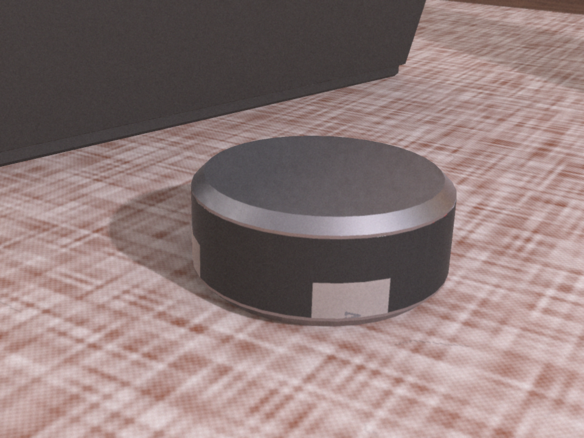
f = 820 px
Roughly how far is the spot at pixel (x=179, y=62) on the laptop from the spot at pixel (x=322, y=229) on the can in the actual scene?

~0.203 m.

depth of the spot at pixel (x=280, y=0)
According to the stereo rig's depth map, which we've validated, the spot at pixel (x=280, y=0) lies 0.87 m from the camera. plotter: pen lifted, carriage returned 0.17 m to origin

0.87 m.

